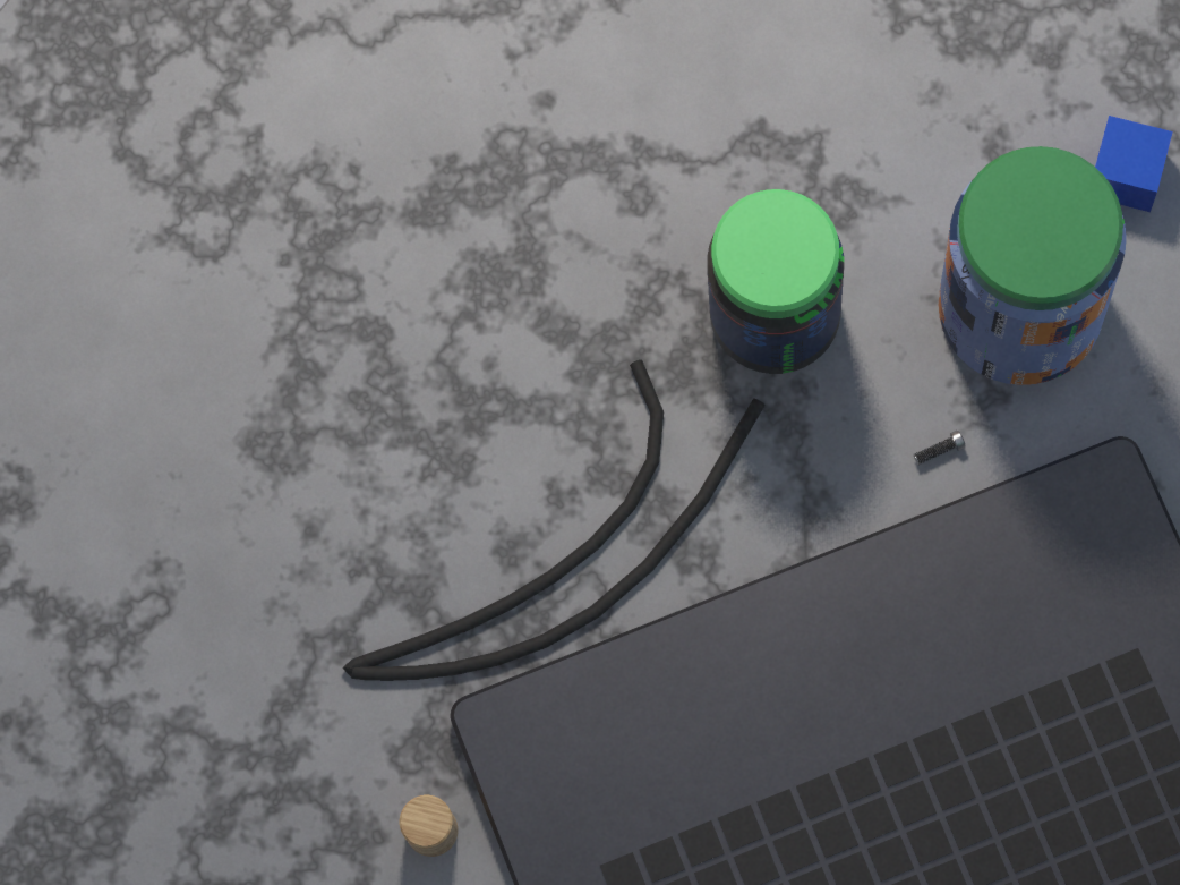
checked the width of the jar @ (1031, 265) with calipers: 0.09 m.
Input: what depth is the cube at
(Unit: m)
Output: 1.95
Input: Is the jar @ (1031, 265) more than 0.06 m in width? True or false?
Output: True.
